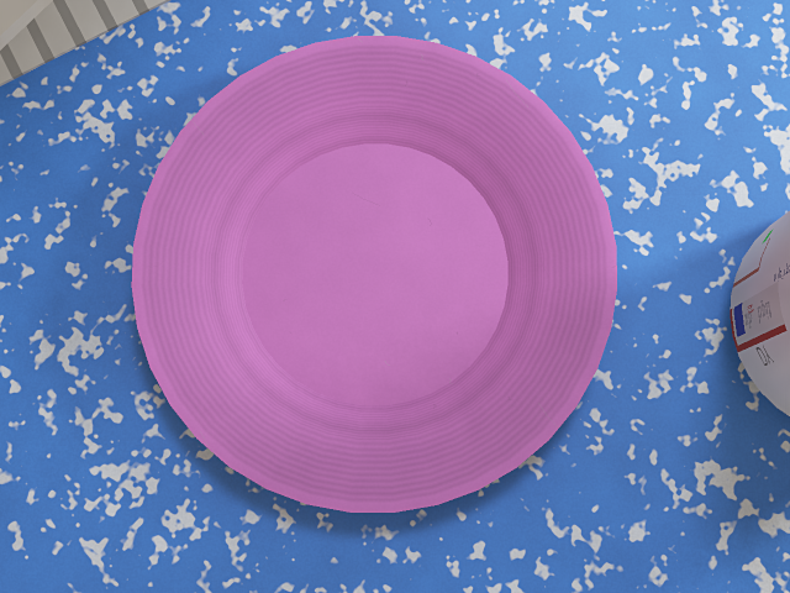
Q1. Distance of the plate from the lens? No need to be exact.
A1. 40 centimetres

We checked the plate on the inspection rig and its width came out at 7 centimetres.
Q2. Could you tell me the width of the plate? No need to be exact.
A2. 7 centimetres

